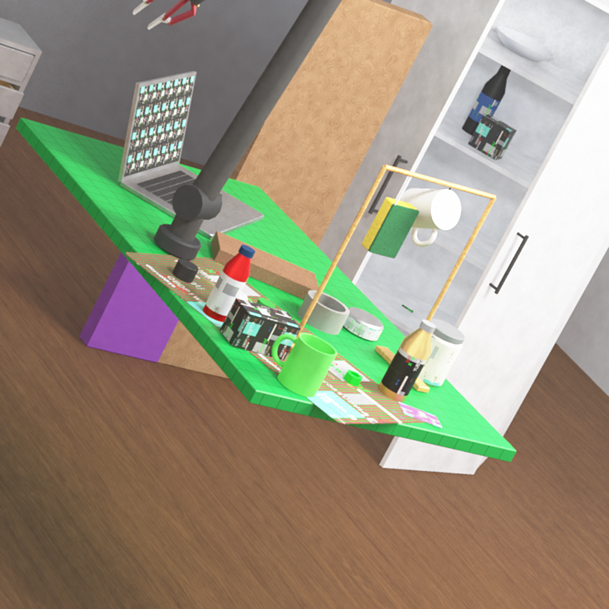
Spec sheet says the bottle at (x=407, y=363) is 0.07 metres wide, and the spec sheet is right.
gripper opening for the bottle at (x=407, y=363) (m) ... 0.07
